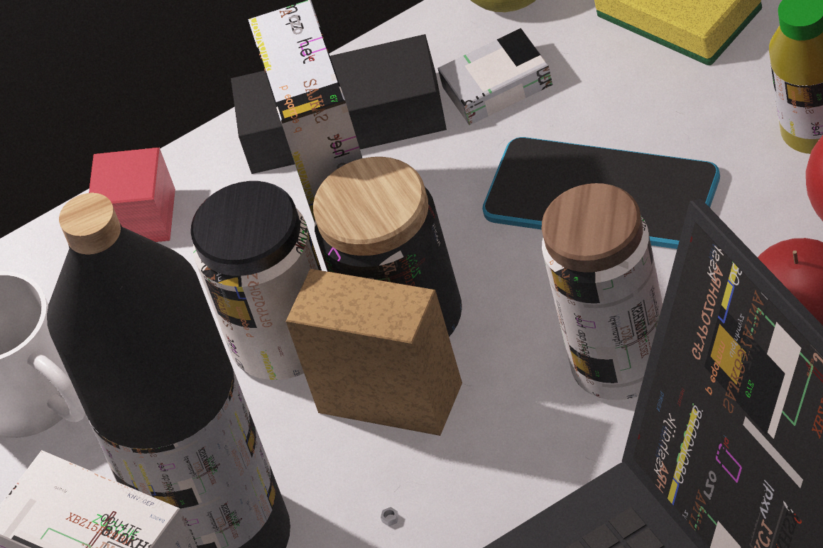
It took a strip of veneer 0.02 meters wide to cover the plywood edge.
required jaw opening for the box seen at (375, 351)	0.11 meters.
